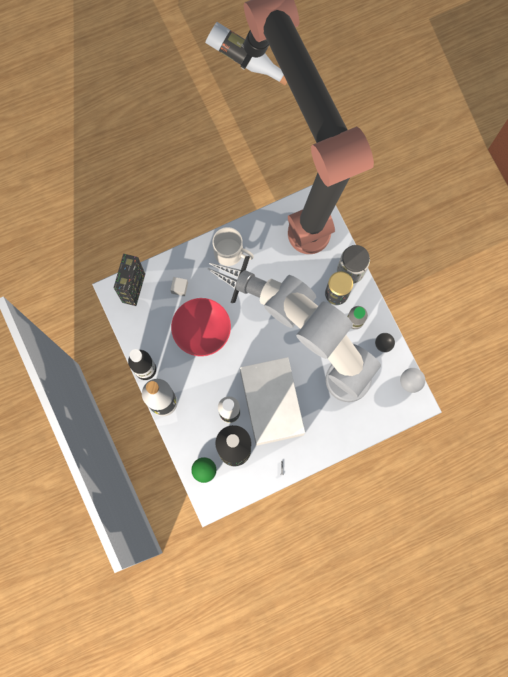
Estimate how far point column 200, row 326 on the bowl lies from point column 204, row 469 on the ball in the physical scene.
0.4 metres
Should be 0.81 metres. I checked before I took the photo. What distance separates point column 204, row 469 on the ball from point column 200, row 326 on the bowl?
0.81 metres
